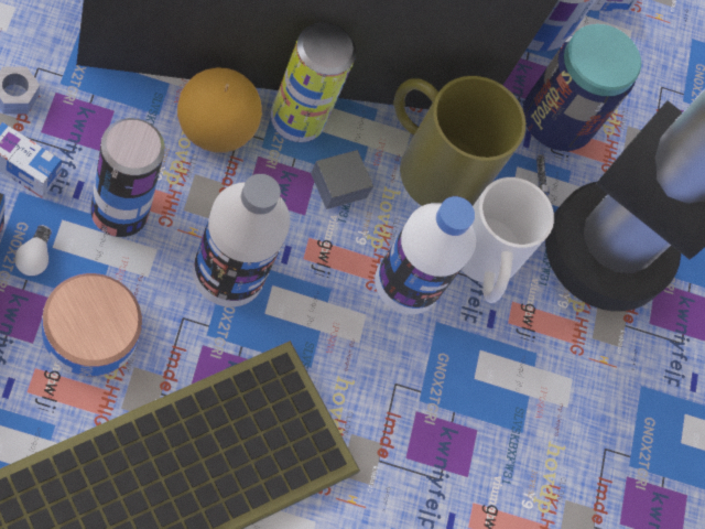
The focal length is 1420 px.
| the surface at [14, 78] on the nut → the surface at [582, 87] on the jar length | 0.52 m |
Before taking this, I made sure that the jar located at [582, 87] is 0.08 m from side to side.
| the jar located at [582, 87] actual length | 0.14 m |
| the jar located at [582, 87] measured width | 0.08 m |
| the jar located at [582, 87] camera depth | 1.42 m |
